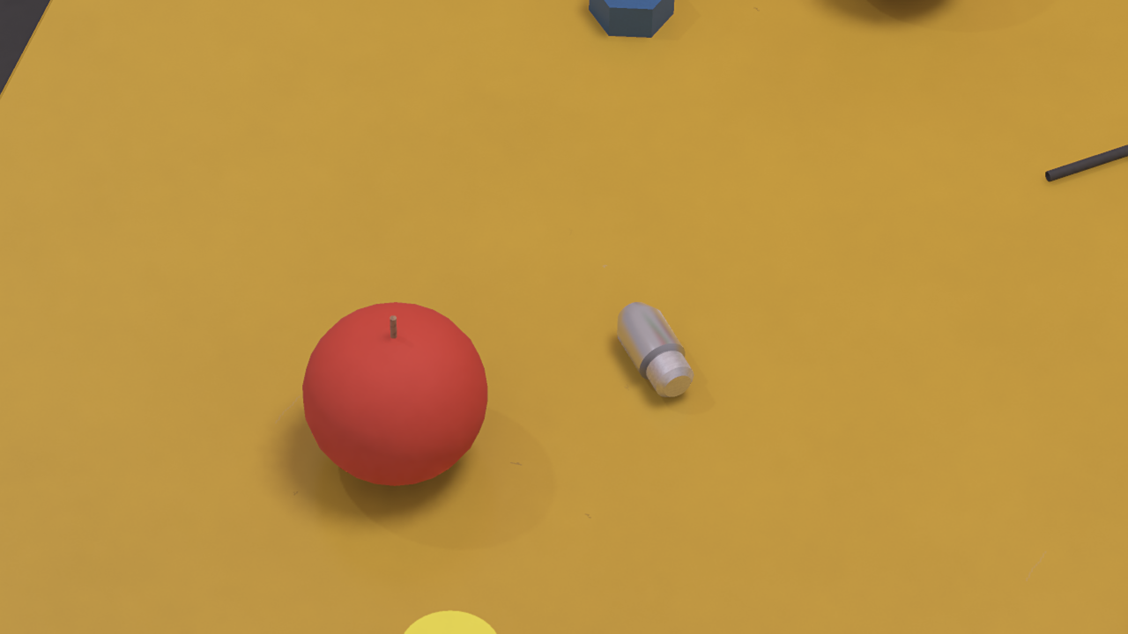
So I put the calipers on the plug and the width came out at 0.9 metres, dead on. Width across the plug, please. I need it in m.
About 0.02 metres, going by the photo. Is 0.9 metres a typo?
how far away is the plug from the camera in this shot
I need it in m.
Around 1.43 metres.
